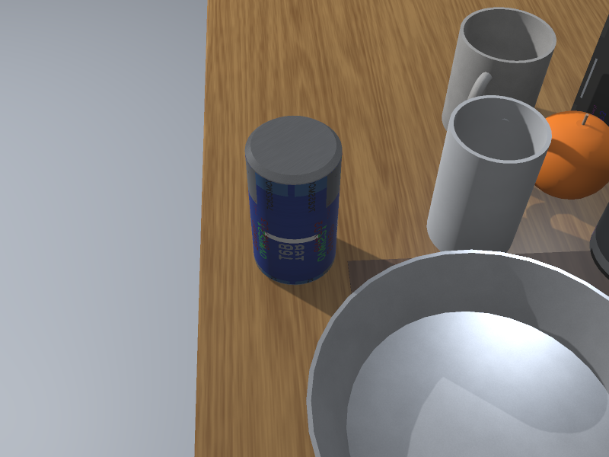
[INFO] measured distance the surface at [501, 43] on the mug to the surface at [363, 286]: 30 cm
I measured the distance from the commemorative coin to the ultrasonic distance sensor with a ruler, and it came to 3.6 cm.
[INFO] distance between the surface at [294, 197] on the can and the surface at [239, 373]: 13 cm
